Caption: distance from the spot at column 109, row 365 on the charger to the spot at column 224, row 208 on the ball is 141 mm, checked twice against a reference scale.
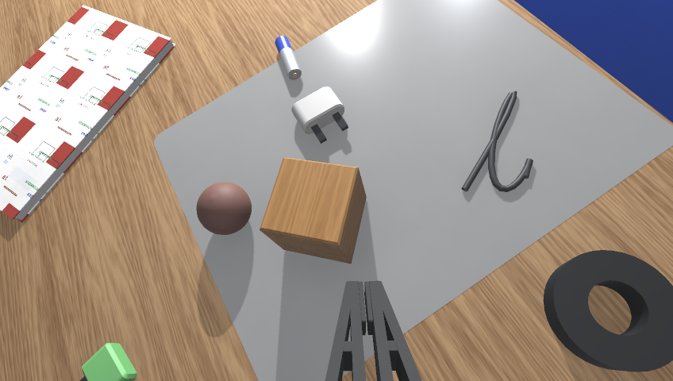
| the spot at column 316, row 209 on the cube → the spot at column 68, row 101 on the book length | 339 mm |
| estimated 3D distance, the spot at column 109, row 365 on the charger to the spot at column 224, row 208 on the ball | 141 mm |
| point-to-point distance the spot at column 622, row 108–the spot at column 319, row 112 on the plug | 245 mm |
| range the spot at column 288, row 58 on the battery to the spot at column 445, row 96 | 156 mm |
